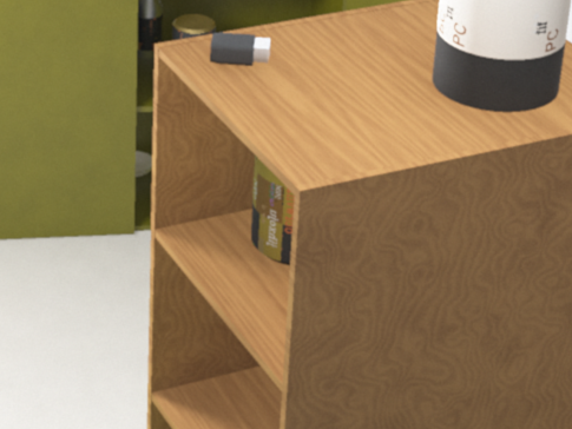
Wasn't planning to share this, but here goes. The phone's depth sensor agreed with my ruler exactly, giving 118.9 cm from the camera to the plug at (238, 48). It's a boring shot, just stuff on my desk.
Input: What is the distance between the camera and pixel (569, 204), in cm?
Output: Roughly 116.7 cm.
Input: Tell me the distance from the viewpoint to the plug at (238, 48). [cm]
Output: 118.9 cm.
